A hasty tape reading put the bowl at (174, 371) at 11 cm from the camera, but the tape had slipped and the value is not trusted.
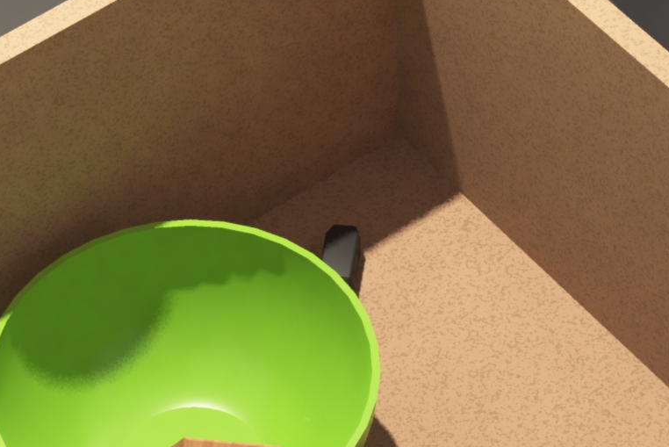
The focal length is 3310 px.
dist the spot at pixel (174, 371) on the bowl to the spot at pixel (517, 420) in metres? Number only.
0.14

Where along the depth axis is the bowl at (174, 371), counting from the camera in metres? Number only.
1.33

